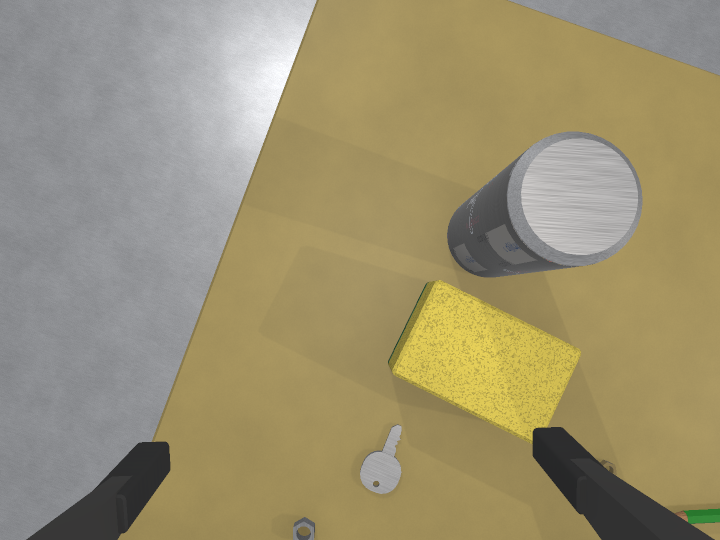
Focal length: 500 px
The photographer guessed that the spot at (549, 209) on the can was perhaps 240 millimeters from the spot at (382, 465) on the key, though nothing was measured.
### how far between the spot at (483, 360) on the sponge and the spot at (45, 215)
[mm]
Straight line: 999 millimeters.

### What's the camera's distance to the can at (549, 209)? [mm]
Close to 192 millimeters.

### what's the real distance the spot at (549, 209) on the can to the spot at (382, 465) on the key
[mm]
It comes to 199 millimeters.

